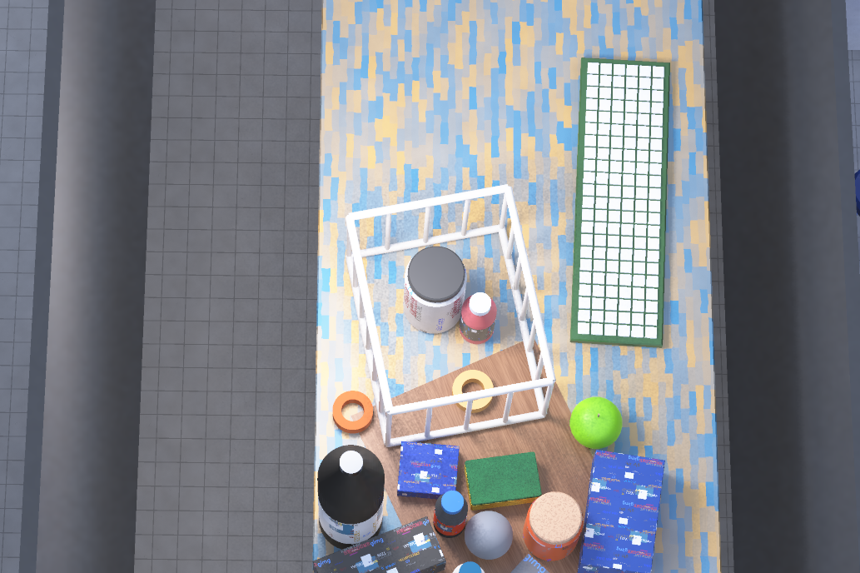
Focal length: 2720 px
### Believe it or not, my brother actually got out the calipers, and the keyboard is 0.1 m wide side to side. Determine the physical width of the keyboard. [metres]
0.1 m

